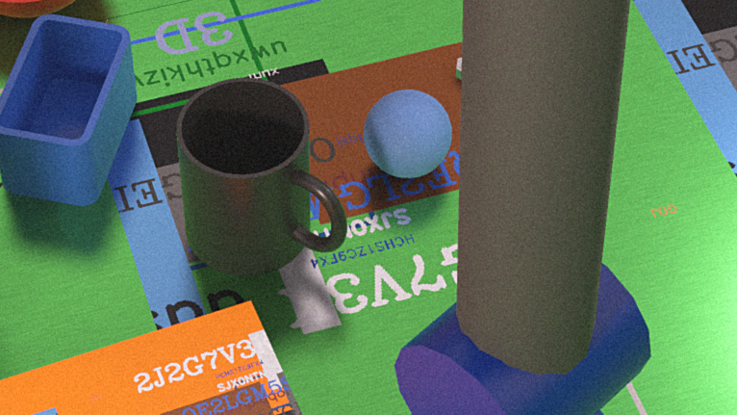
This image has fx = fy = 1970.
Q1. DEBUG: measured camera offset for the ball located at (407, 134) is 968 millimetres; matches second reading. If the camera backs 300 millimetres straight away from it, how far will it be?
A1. 1268 millimetres

